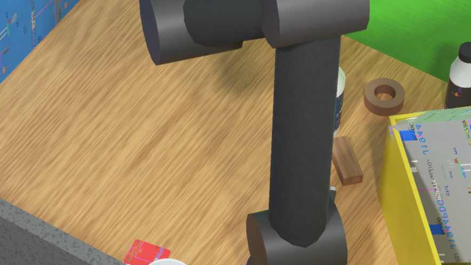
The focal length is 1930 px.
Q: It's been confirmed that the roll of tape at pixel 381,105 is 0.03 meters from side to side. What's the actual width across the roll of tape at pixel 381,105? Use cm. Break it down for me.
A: True size ≈ 3.0 cm (as stated)
Answer: 3.0 cm
